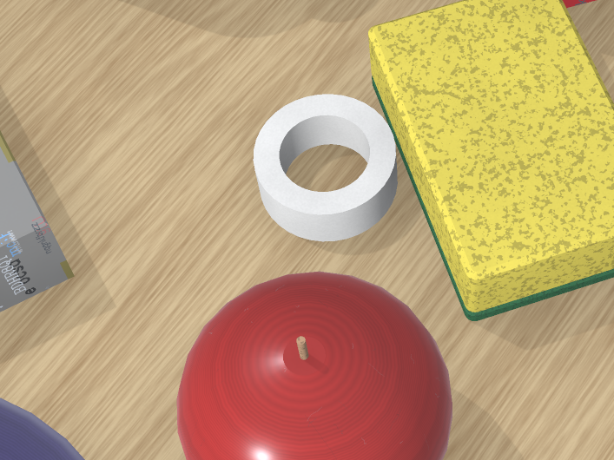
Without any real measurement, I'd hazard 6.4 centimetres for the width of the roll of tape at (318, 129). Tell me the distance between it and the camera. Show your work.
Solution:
Actual size ≈ 4.9 cm
Edge pixels: (255, 172), (396, 163)
Apparent size = √((396 − 255)² + (172 − 163)²) = 141 px
Focal length ≈ 1420 px
Depth = focal length × actual size / apparent size = 1420 × 4.9 / 141 = 49.3 cm
